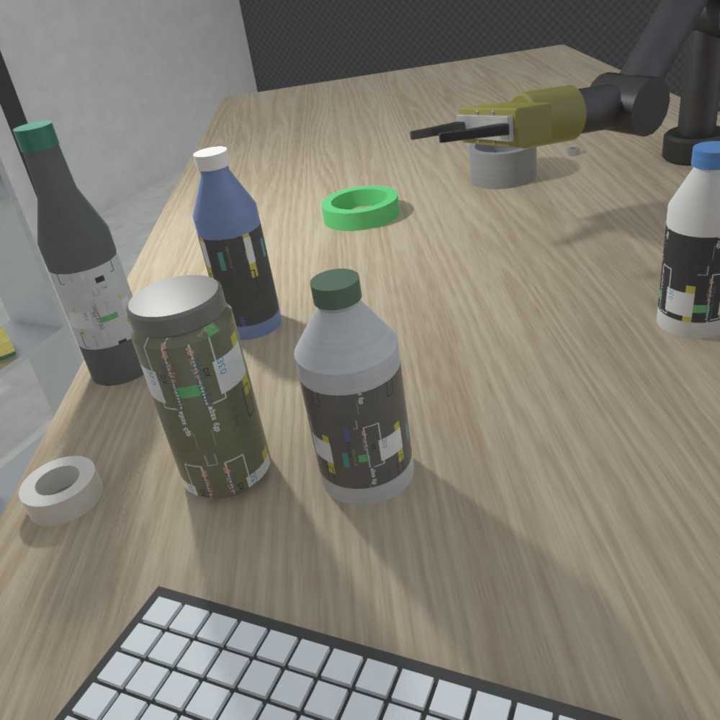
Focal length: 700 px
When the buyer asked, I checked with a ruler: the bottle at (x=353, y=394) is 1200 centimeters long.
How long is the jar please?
15.6 centimeters.
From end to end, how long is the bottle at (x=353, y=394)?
1200 centimeters can't be right. It looks like about 16 centimeters.
